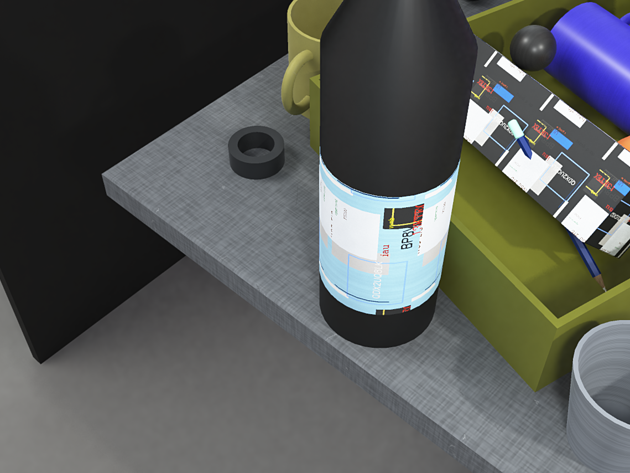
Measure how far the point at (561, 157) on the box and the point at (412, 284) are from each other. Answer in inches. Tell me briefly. They're about 6.4 in apart.
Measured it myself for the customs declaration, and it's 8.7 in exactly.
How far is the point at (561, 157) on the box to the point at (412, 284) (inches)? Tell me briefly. The stated value is 8.7 in.
